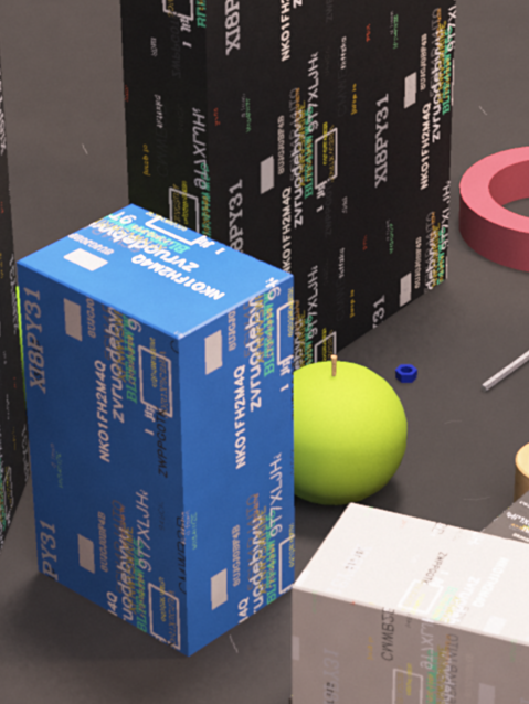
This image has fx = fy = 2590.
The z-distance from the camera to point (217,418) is 1076 millimetres.
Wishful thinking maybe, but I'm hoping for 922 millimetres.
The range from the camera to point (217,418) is 1076 millimetres.
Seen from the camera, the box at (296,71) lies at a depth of 1225 millimetres.
